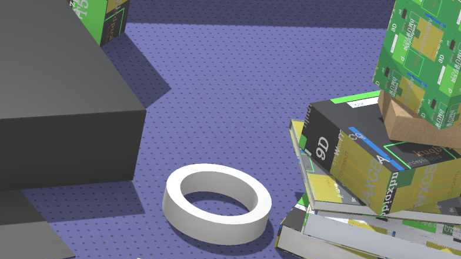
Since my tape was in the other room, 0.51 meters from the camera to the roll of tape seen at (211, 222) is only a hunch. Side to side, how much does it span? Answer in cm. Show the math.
Depth ≈ 140.9 cm
Edge pixels: (165, 191), (267, 217)
Span in pixels = sqrt((267 - 165)^2 + (217 - 191)^2) = 105 px
Focal length ≈ 1490 px
True span = depth * span in pixels / focal length = 140.9 * 105 / 1490 = 9.9 cm
